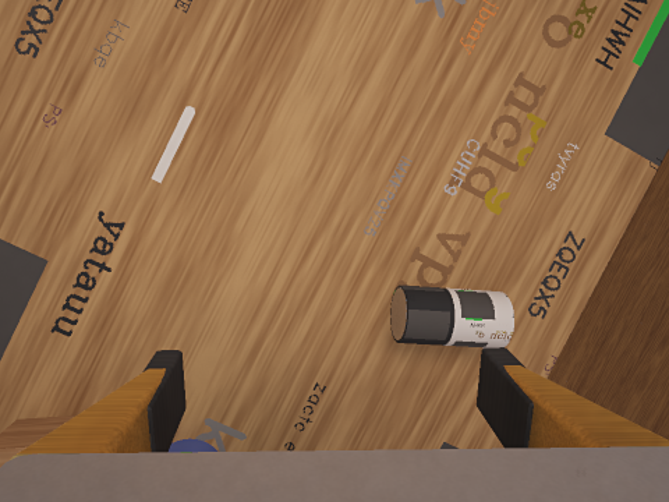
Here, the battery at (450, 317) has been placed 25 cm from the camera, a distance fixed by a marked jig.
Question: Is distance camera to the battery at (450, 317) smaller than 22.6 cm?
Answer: no

